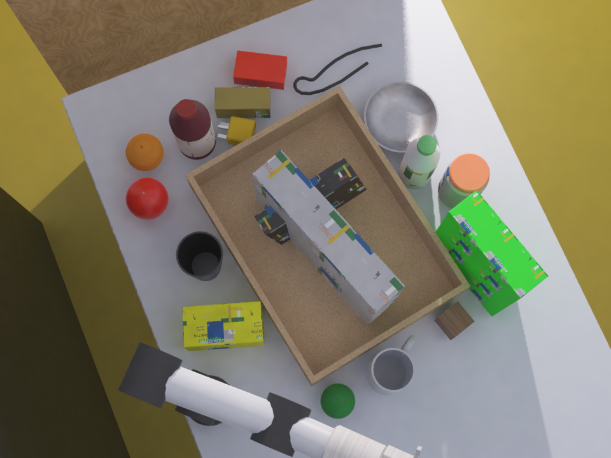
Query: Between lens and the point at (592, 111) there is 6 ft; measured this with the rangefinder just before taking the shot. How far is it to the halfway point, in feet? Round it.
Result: 3 ft
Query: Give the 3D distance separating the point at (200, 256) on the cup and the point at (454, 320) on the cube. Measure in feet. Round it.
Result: 1 ft
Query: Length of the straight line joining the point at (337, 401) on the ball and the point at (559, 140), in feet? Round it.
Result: 3 ft
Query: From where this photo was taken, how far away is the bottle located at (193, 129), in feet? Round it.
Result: 4 ft
